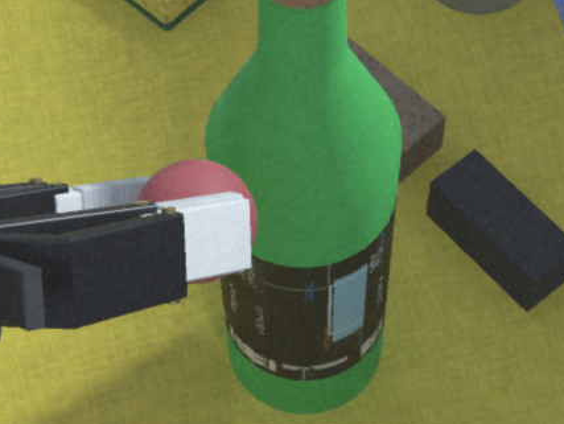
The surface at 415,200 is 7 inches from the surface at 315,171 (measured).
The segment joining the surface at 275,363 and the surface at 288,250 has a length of 3 inches.
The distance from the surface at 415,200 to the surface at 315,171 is 7 inches.
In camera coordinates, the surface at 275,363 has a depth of 20 inches.
